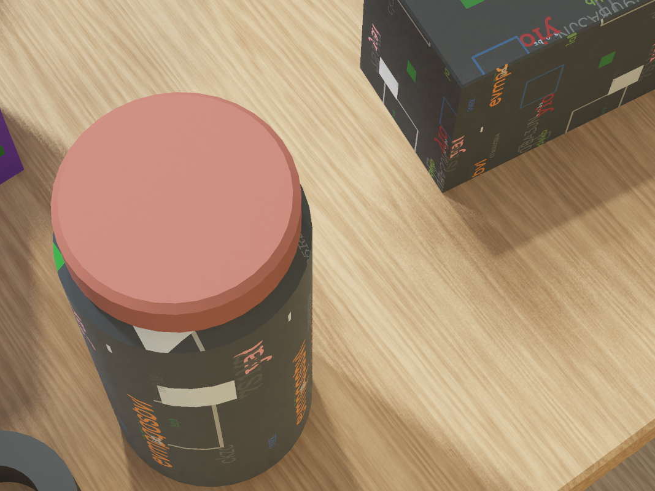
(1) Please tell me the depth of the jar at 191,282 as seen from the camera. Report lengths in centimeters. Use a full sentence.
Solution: The range from the camera to the jar at 191,282 is 31.5 cm.
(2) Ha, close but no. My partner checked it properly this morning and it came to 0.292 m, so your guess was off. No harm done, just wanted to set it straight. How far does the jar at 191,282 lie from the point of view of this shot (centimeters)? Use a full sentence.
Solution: Along the camera's viewing axis, the jar at 191,282 is 29.2 cm out.
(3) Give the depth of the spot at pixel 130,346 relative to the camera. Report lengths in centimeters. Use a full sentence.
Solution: The camera sees the spot at pixel 130,346 at a depth of 30.6 cm.
